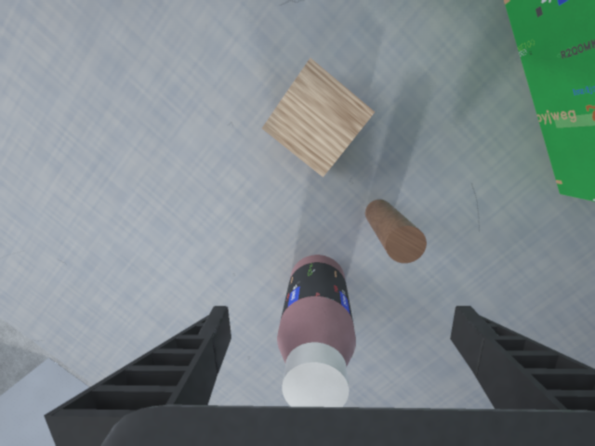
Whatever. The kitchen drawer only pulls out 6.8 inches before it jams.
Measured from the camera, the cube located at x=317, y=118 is 6.2 inches away.
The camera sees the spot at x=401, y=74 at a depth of 7.4 inches.
